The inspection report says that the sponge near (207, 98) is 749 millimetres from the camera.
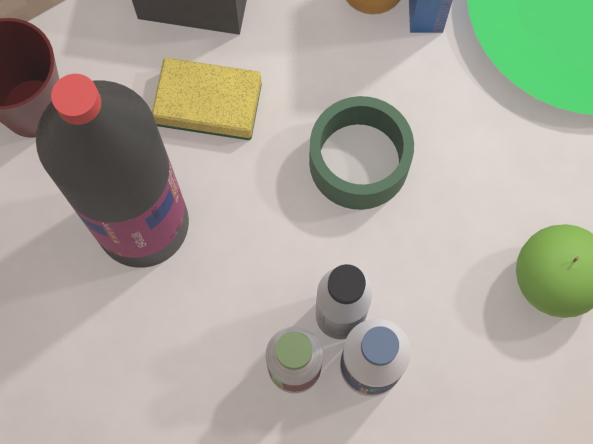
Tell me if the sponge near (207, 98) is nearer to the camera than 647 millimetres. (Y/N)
N
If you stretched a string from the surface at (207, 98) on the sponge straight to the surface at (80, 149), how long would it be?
215 millimetres
